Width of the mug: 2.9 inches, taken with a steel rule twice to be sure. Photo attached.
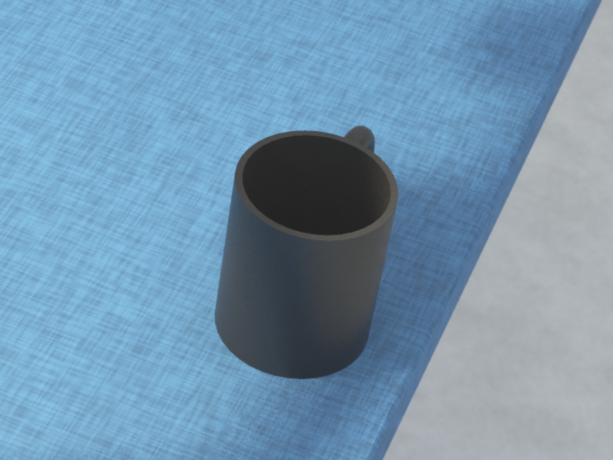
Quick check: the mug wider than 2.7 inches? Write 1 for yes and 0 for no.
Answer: 1
